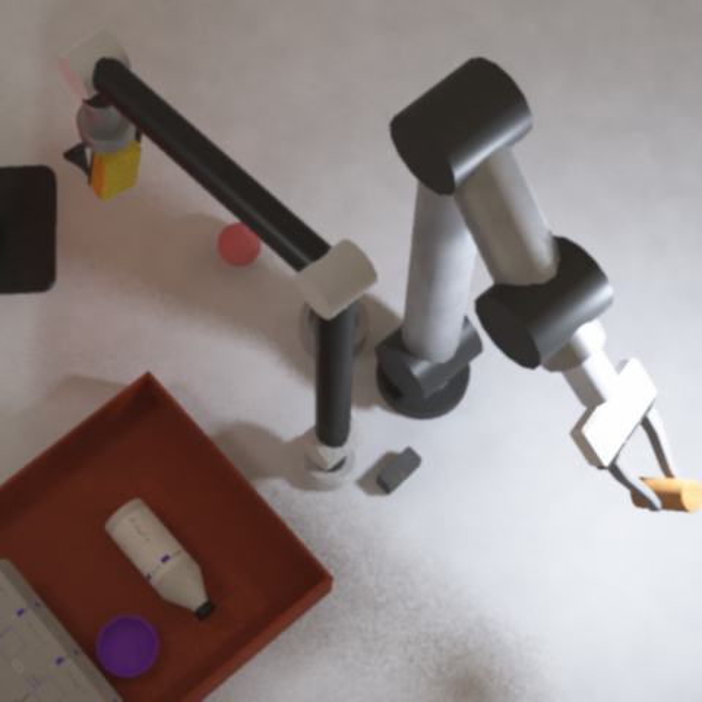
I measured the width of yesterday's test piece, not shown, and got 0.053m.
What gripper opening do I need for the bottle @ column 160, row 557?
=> 0.06m
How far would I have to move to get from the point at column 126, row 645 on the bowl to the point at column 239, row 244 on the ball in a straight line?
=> 0.61m
